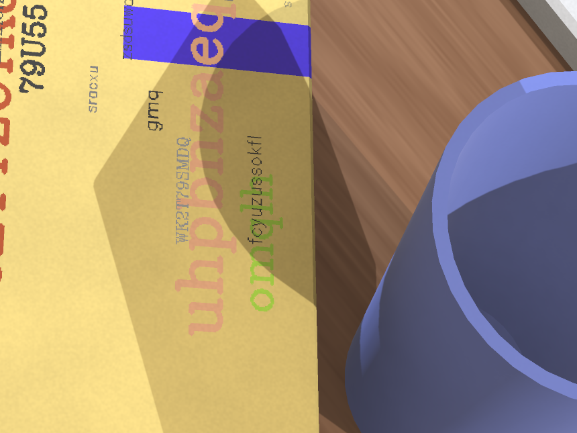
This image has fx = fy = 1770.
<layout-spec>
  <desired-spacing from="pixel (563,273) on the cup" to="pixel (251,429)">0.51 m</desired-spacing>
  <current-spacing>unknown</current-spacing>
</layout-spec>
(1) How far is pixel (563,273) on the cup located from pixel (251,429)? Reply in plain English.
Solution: Estimated: 0.096 m.
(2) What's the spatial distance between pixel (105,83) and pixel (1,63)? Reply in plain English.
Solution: Somewhere around 0.021 m.
